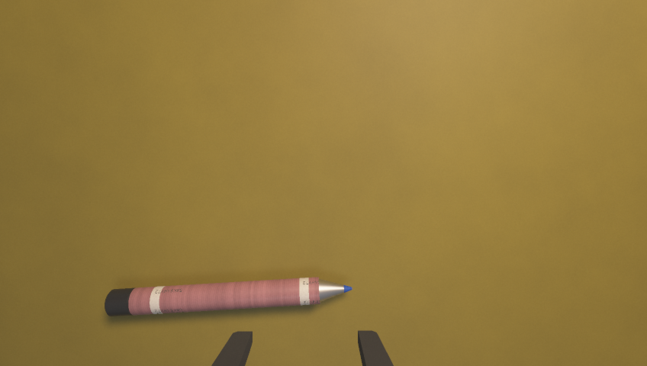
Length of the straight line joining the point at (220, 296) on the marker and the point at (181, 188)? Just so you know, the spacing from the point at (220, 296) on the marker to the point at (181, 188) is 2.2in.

2.2in

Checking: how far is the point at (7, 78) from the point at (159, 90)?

2.9in

